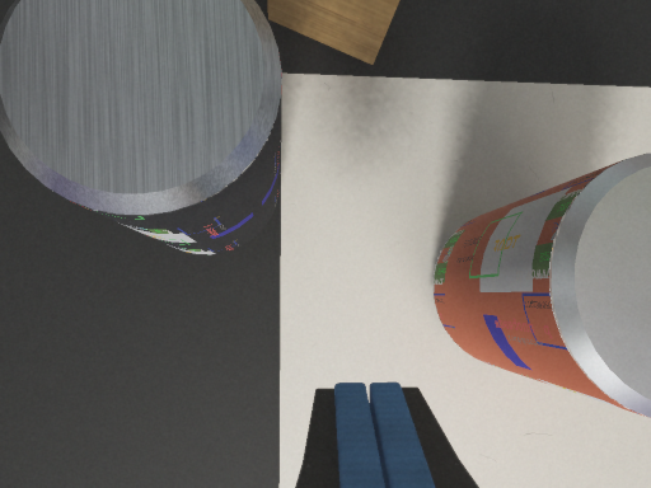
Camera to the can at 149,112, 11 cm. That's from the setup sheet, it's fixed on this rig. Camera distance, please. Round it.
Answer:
11 cm
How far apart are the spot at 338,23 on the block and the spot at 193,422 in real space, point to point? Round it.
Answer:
around 19 cm
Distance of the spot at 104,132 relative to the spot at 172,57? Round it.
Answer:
around 2 cm
